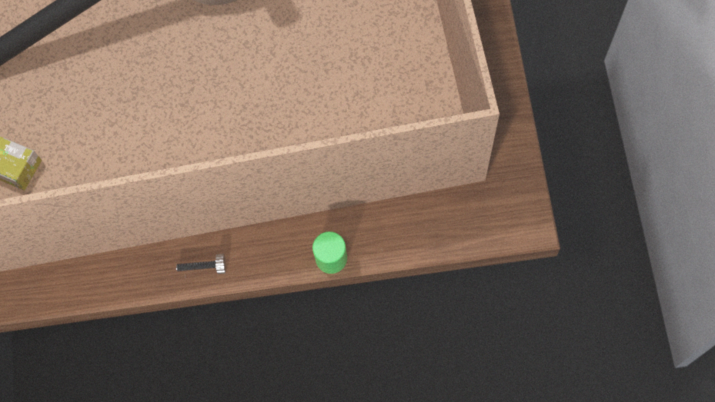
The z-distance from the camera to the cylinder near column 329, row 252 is 106 centimeters.
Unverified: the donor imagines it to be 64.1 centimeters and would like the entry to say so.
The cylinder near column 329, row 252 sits 106 centimeters from the camera.
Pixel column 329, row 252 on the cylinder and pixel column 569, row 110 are 108.8 centimeters apart.
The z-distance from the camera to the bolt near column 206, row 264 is 108.9 centimeters.
